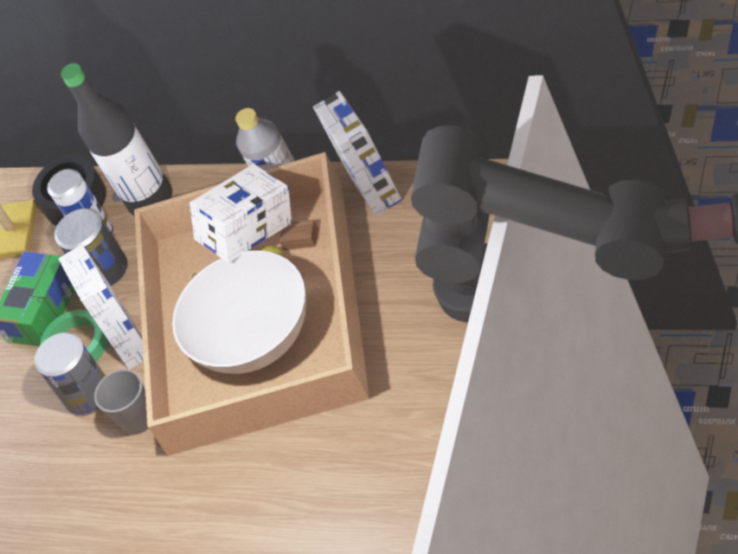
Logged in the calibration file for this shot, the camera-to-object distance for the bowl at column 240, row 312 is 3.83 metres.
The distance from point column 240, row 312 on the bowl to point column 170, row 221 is 0.21 metres.
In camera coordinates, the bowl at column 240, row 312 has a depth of 3.83 metres.
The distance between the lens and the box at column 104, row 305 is 3.74 metres.
